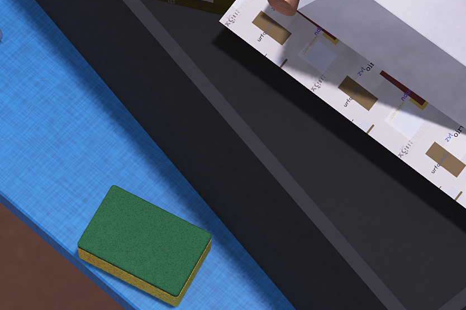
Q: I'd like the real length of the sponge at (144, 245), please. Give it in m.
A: 0.1 metres.
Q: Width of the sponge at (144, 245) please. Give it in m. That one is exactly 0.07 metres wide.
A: 0.07 metres.
